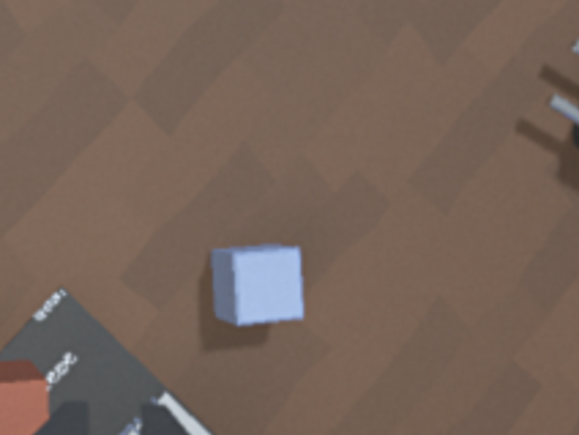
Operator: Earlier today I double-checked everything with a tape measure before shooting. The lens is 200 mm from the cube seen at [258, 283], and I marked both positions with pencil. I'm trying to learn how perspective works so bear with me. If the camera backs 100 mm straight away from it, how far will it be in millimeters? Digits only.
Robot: 300
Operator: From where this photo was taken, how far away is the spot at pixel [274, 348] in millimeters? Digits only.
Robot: 218
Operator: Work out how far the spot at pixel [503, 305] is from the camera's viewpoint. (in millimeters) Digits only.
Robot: 242
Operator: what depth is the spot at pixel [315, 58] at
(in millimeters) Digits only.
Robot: 221
